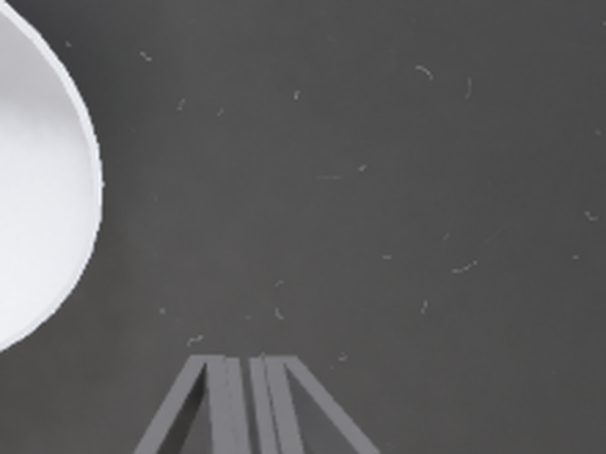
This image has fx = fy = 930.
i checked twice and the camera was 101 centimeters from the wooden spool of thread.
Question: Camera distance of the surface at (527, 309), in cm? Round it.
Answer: 40 centimeters.

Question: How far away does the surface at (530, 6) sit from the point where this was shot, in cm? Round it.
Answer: 34 centimeters.

